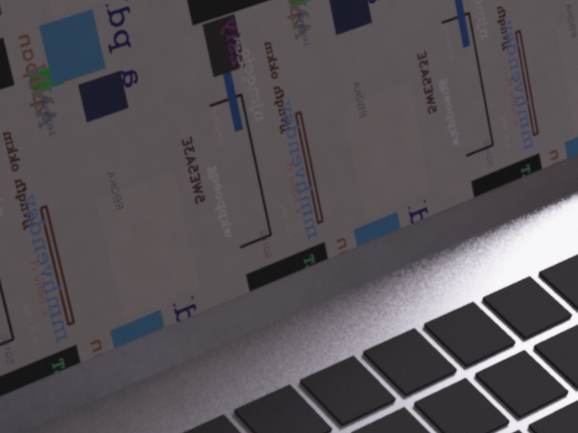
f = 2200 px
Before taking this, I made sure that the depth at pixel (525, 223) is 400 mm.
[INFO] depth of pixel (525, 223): 400 mm
